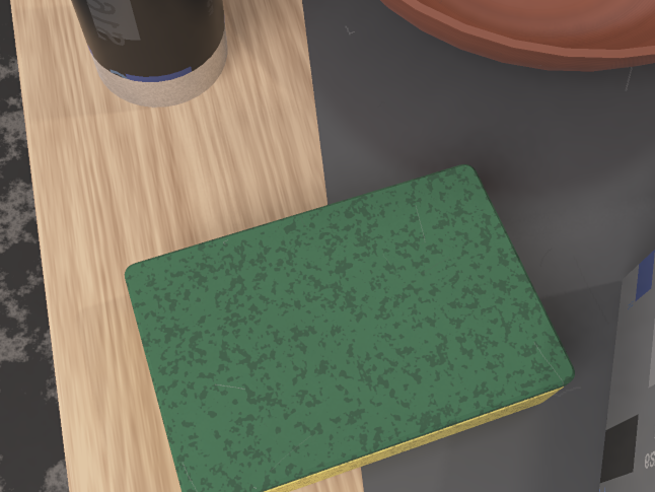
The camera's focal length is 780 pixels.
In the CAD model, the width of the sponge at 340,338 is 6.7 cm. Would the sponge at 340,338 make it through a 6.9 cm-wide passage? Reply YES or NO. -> YES
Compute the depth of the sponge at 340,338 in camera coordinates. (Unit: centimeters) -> 19.6
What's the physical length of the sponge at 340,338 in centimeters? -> 10
